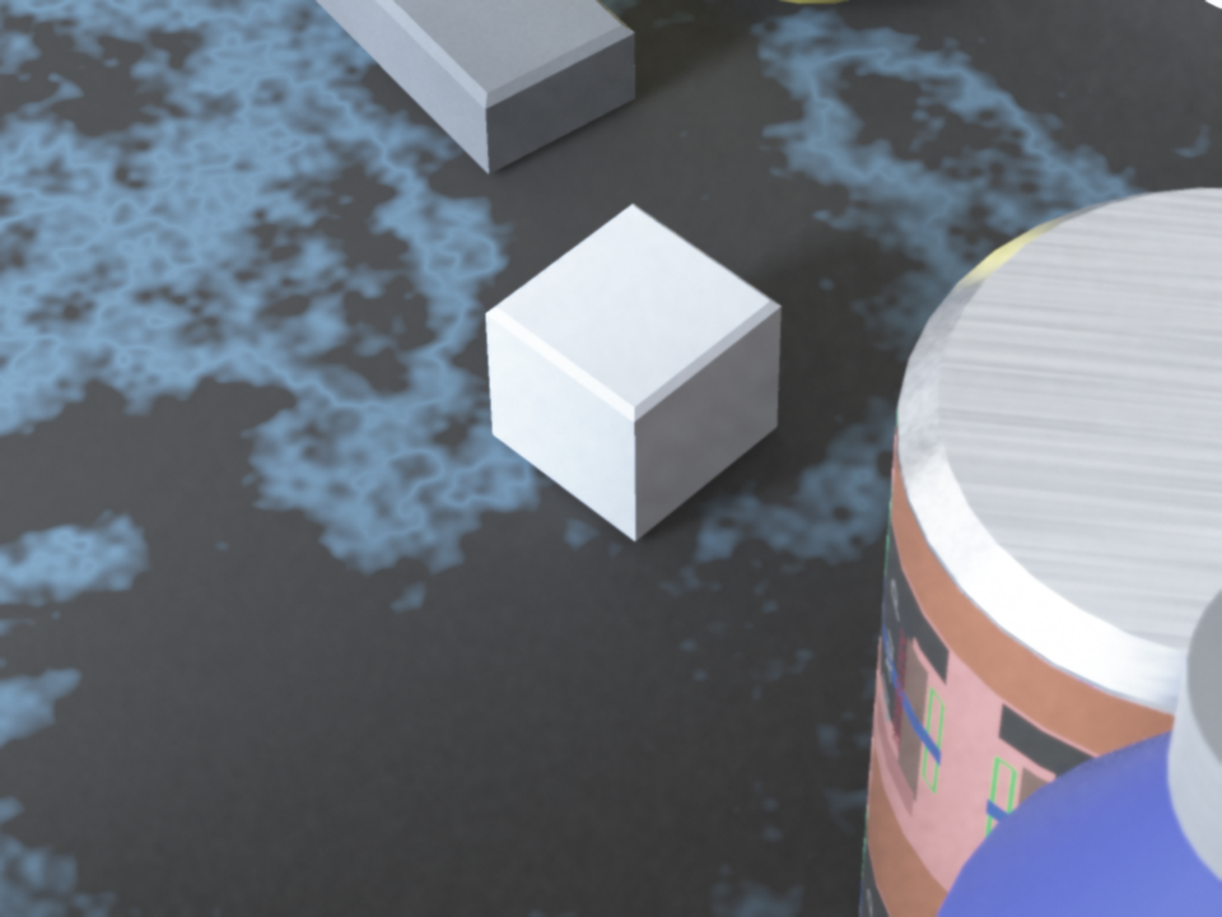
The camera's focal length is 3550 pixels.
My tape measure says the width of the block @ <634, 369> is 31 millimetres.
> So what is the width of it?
31 millimetres
